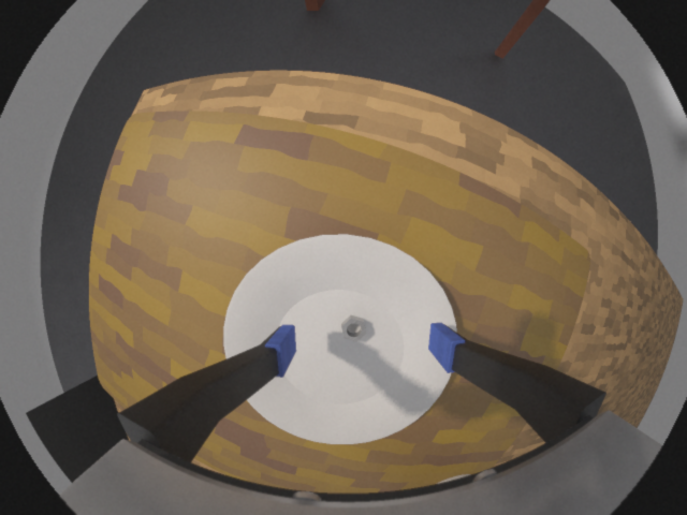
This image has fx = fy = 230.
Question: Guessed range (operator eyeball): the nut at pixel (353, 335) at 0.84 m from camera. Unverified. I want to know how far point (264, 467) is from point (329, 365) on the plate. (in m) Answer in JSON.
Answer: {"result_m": 0.18}

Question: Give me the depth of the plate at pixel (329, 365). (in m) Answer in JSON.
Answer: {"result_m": 0.167}

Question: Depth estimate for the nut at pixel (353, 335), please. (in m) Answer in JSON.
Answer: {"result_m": 0.16}

